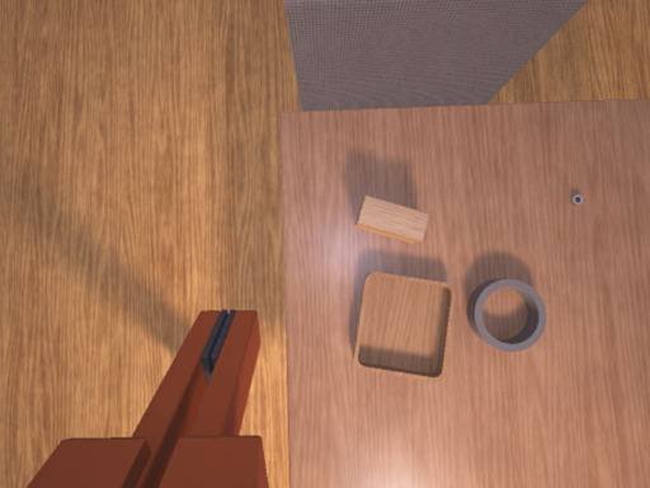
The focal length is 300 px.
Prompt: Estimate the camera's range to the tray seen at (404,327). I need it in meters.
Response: Around 0.427 meters.

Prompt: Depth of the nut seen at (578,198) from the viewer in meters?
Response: The nut seen at (578,198) sits about 0.439 meters away.

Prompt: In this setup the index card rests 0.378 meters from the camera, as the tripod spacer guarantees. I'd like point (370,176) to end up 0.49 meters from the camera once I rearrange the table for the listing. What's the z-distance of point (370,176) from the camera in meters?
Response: Looks like 0.446 meters.

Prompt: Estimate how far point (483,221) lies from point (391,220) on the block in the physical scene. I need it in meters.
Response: About 0.149 meters.

